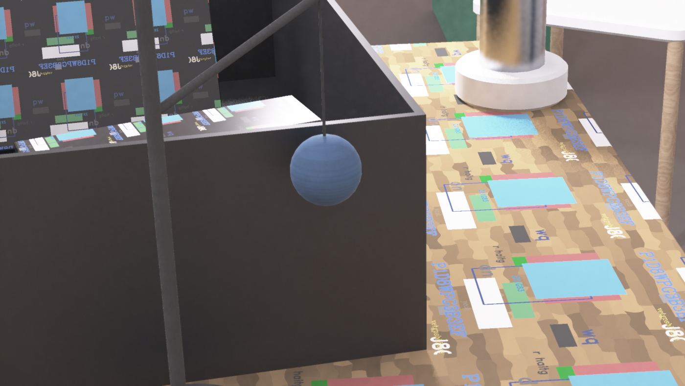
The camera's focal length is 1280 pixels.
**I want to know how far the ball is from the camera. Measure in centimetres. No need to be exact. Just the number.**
74

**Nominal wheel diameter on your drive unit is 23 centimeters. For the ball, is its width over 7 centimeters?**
no

